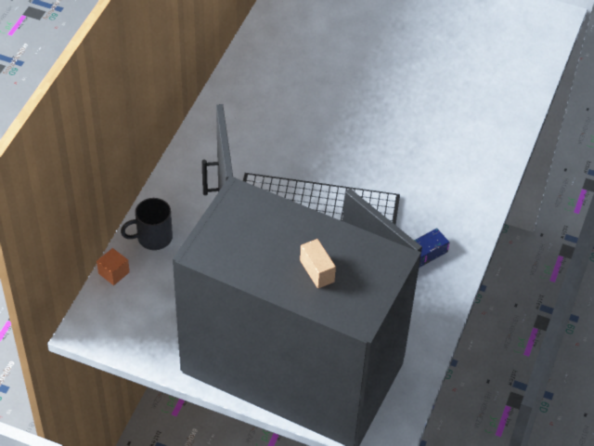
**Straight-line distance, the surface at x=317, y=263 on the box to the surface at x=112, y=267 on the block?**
The Euclidean distance from the surface at x=317, y=263 on the box to the surface at x=112, y=267 on the block measures 2ft.

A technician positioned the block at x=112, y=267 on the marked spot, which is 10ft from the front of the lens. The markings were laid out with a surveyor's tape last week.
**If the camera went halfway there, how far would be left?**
That comes to 5ft.

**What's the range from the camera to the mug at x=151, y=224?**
The scene depth at the mug at x=151, y=224 is 10ft.

